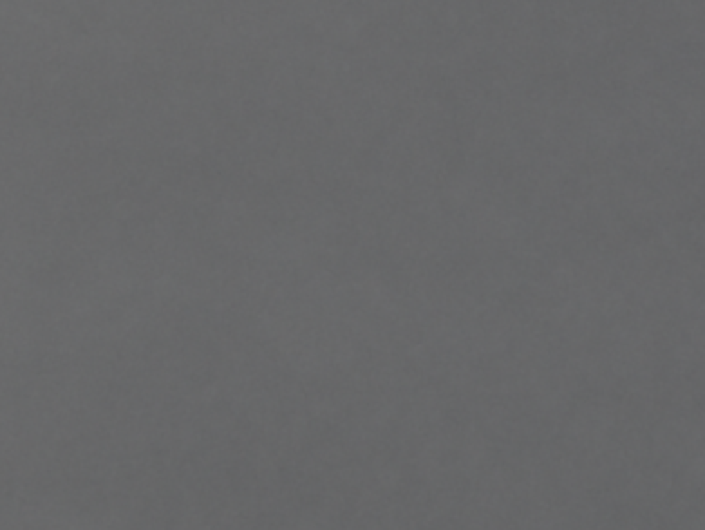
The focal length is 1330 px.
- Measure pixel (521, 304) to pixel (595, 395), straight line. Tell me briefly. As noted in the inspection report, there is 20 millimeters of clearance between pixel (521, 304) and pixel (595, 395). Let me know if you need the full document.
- Straight line: 20 millimeters.
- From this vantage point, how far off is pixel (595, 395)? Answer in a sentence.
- The depth is 160 millimeters.
